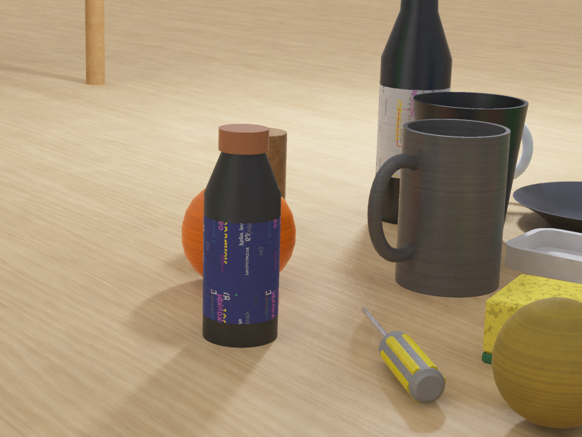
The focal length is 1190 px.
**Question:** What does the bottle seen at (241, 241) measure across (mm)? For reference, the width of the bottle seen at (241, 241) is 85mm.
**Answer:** 85

